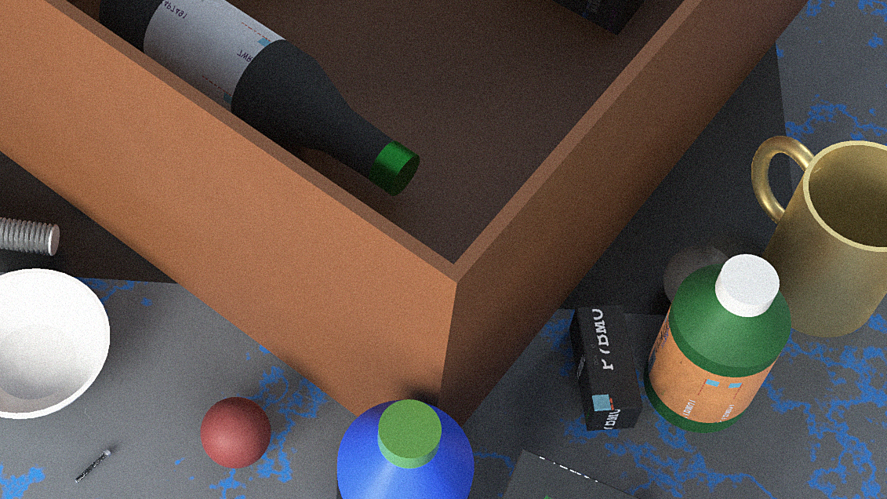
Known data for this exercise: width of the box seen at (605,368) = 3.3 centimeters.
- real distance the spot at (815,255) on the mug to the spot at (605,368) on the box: 13.3 centimeters
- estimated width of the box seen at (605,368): 3.3 centimeters
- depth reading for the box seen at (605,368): 82.7 centimeters
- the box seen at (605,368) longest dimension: 7.1 centimeters
